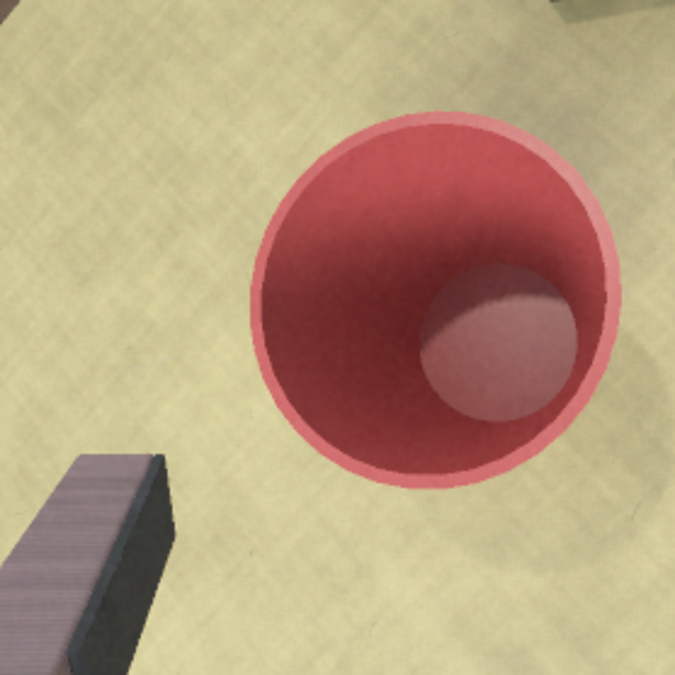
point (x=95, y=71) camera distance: 347 mm
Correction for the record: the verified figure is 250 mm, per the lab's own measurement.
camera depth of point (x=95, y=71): 250 mm
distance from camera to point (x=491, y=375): 194 mm
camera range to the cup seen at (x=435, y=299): 201 mm
